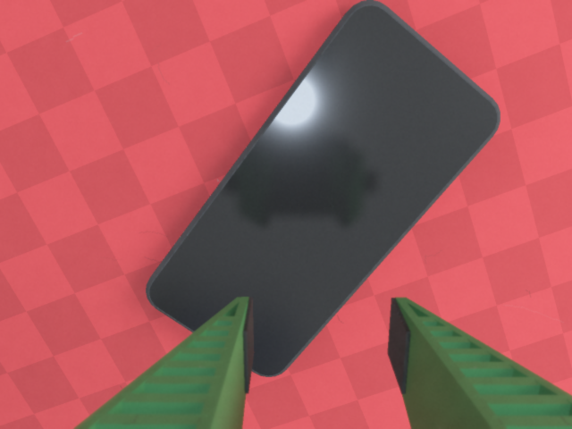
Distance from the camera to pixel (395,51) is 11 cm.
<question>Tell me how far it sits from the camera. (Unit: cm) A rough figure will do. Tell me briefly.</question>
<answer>Using the given value, 11 cm.</answer>
